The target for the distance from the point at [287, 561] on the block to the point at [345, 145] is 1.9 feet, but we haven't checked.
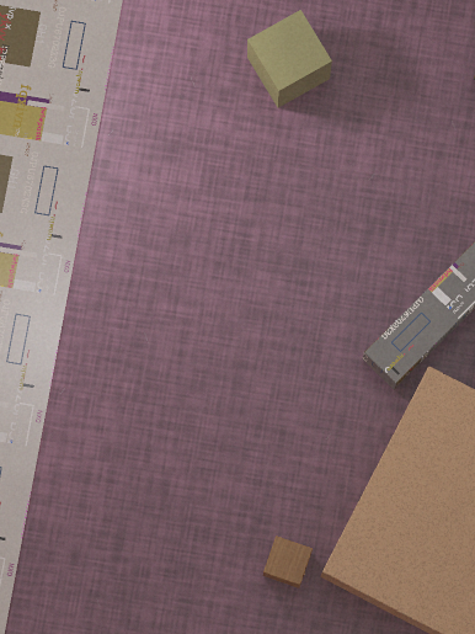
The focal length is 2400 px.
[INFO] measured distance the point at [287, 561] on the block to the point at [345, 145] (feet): 1.4
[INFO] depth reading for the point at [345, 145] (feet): 8
